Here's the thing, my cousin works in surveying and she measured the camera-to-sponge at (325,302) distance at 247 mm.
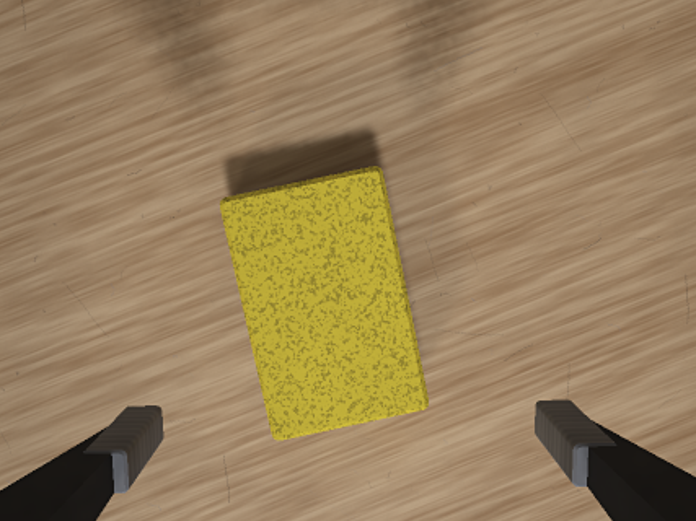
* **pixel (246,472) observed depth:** 282 mm
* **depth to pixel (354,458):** 284 mm
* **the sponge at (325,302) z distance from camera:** 247 mm
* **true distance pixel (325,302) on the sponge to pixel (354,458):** 85 mm
